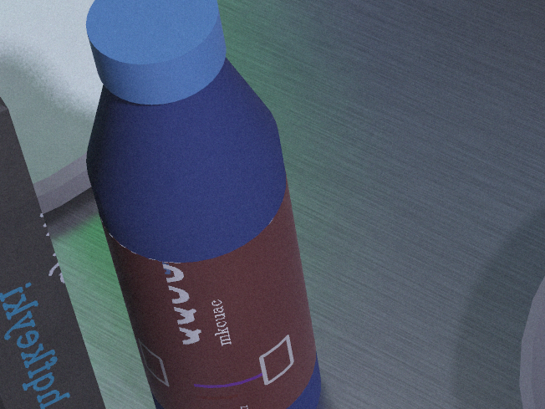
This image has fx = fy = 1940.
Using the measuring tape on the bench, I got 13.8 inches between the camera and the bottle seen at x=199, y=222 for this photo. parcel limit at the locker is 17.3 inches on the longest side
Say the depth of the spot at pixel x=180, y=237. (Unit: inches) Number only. 13.9
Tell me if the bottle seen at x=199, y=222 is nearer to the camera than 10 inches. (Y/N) N
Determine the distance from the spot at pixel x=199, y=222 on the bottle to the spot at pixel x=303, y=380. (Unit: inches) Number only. 2.6
